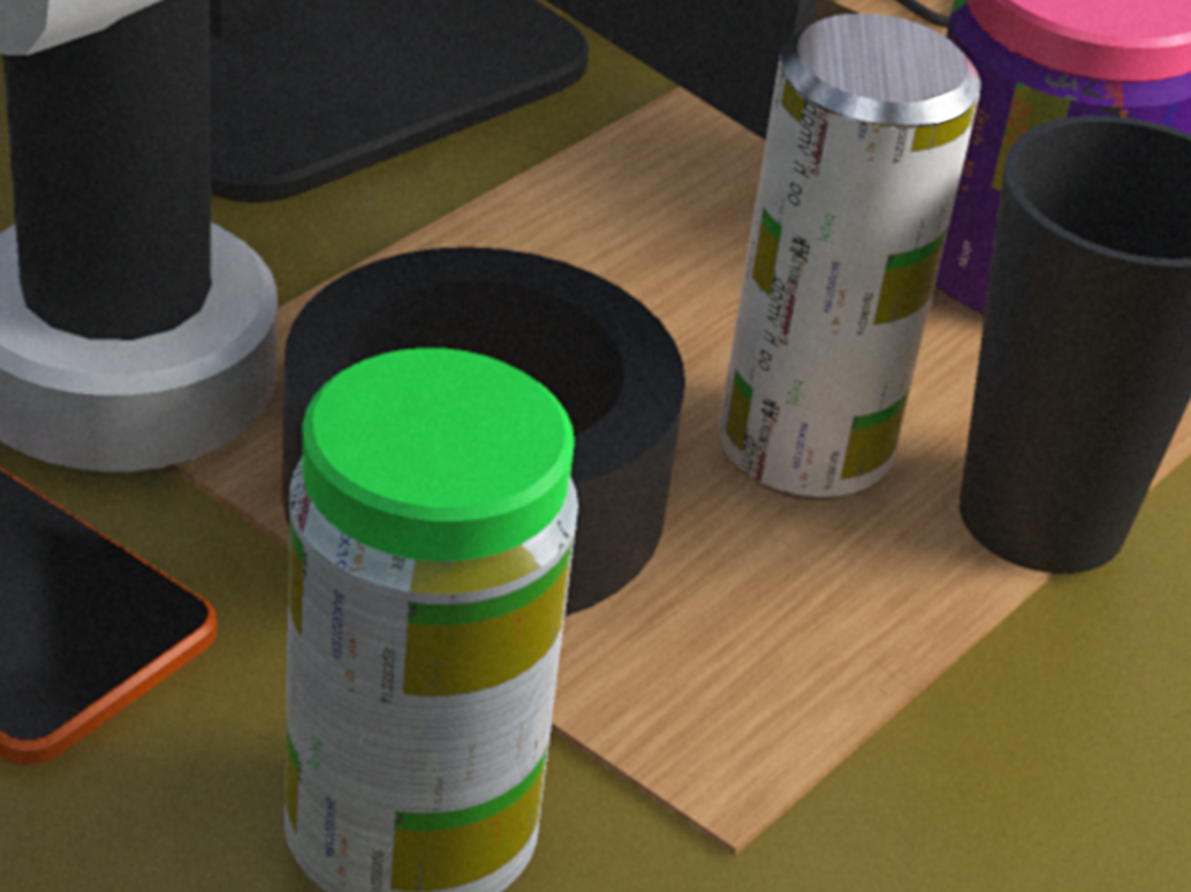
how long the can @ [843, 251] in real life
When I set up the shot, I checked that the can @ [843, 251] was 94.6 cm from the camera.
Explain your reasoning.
Distance ≈ 94.6 cm (from the question)
Opposite edges: (807, 499), (889, 17)
Span in pixels = √((889 - 807)² + (499 - 17)²) = 489 px
Focal length ≈ 2440 px
True span = distance · span in pixels / focal length = 94.6 · 489 / 2440 = 19.0 cm
